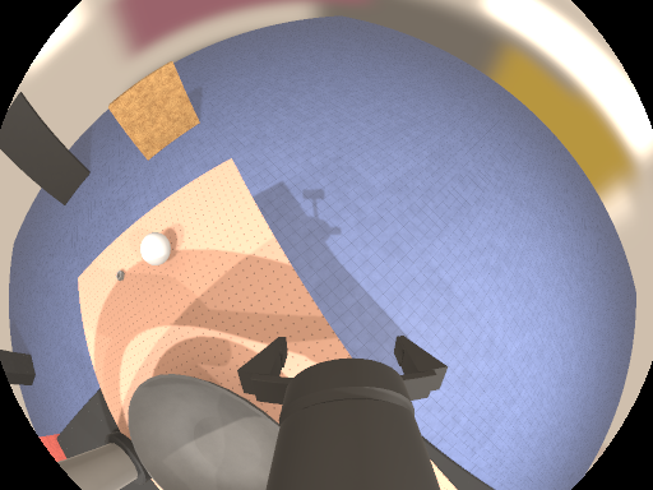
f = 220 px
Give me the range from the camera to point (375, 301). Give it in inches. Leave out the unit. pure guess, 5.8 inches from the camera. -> 33.5
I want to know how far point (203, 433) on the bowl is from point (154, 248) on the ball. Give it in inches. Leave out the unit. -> 8.4
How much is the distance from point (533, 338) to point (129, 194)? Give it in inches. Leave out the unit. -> 109
